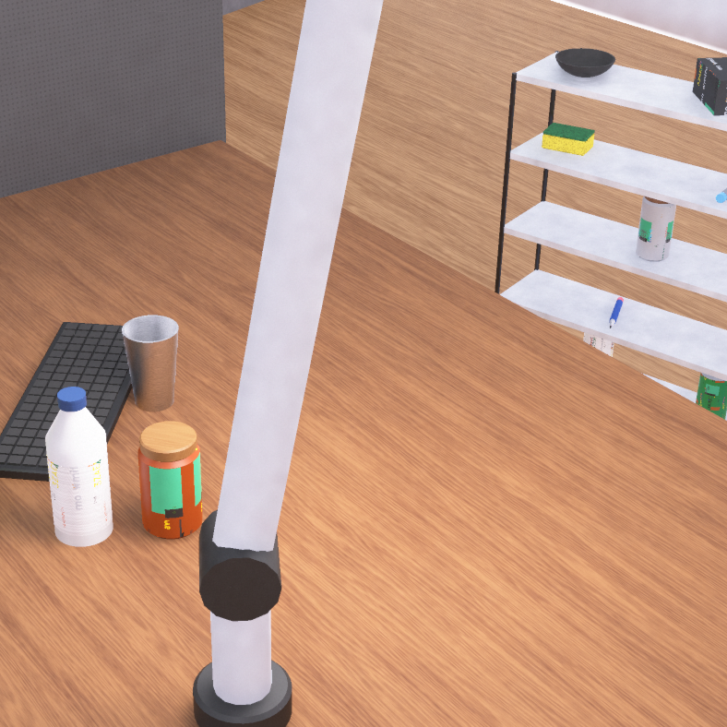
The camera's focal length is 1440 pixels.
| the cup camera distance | 5.8 feet |
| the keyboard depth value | 6.2 feet |
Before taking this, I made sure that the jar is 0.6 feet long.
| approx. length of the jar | 0.6 feet |
